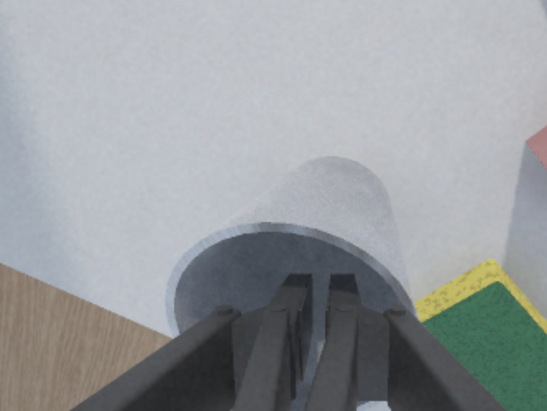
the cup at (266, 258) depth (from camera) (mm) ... 200
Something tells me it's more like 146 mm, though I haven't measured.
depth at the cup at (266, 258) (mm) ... 200
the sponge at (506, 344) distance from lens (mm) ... 185
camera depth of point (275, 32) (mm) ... 184
